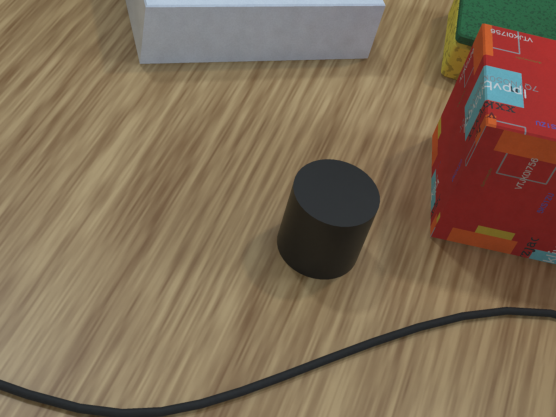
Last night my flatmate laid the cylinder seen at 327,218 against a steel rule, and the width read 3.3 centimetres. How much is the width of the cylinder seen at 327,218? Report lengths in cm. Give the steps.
Actual size ≈ 3.3 cm (from the question)
So the width is 3.3 cm.
